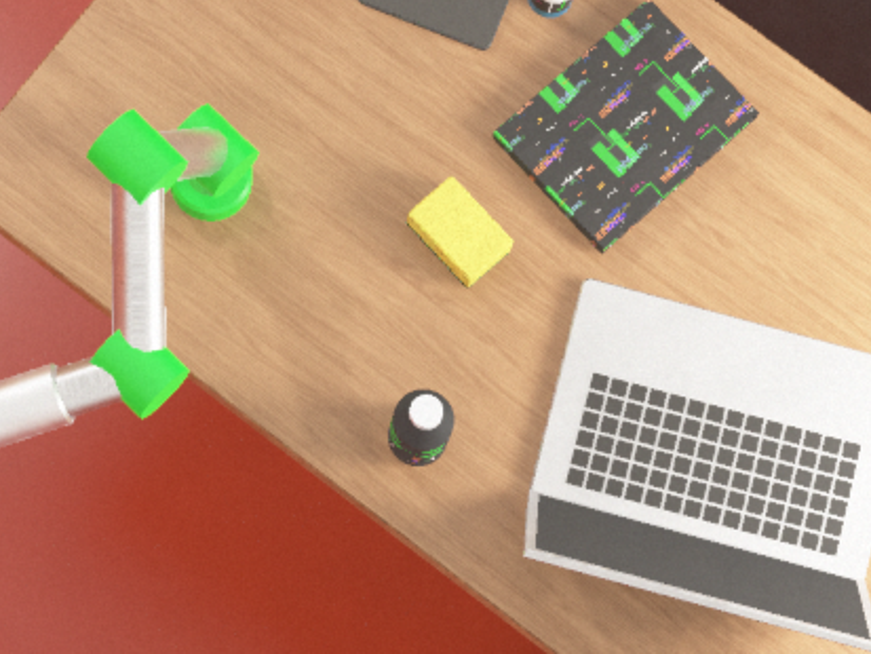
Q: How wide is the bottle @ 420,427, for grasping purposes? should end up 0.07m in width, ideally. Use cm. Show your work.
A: Distance from the camera ≈ 320.3 cm
Opposite edges: (394, 419), (448, 437)
Apparent size = √((448 − 394)² + (437 − 419)²) = 57 px
Focal length ≈ 3460 px
Physical size = distance from the camera × apparent size ÷ focal length = 320.3 × 57 ÷ 3460 = 5.3 cm
